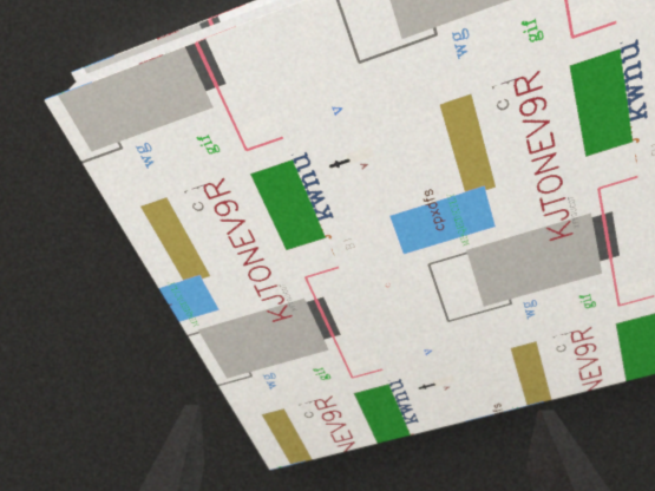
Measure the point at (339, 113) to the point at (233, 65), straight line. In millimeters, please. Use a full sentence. From the point at (339, 113) to the point at (233, 65) it is 25 millimetres.
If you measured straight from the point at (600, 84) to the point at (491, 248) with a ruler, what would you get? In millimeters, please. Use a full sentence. Measured in 3D, the distance from the point at (600, 84) to the point at (491, 248) is 46 millimetres.
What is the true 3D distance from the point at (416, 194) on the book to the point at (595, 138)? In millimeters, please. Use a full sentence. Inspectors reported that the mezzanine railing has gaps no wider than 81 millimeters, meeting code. Measured in 3D, the distance from the point at (416, 194) on the book to the point at (595, 138) is 42 millimetres.
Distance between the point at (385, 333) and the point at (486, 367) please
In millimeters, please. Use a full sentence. In the real scene, the point at (385, 333) and the point at (486, 367) are separated by 31 millimetres, point to point.
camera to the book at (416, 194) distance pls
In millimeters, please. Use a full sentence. The camera is separated from the book at (416, 194) by 164 millimetres.
